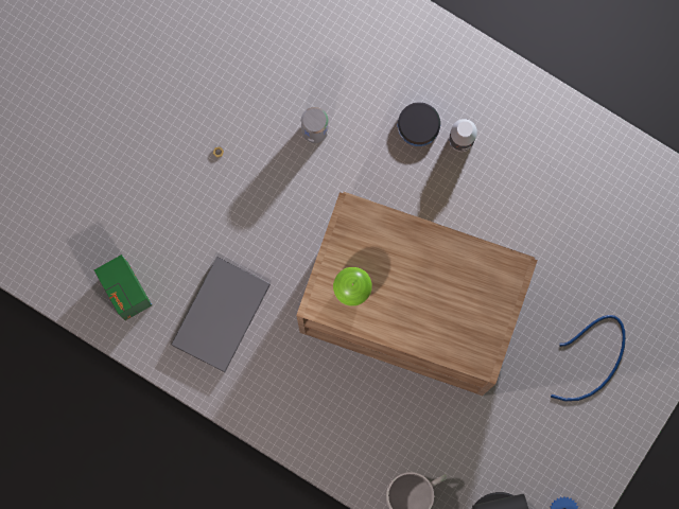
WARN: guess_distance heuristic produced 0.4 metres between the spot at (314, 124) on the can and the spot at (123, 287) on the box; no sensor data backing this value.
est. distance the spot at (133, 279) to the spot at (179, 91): 0.4 metres
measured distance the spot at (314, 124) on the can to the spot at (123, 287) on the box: 0.5 metres
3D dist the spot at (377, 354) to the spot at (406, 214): 0.5 metres
